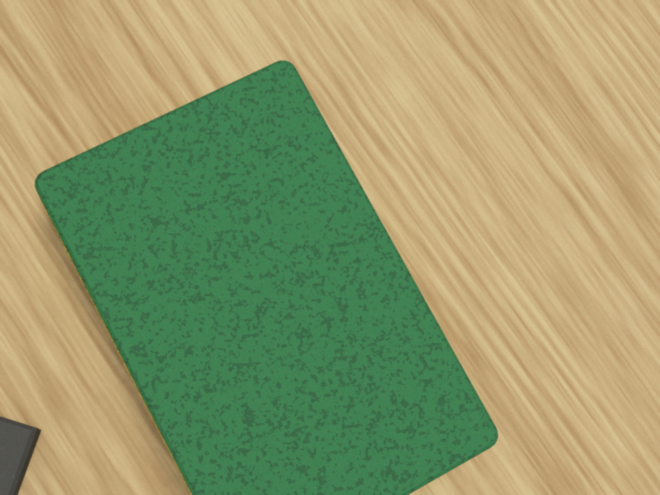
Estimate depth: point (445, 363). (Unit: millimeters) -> 295 mm
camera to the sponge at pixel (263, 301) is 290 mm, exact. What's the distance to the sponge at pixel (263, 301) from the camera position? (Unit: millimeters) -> 290 mm
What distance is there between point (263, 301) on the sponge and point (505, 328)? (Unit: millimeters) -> 83 mm
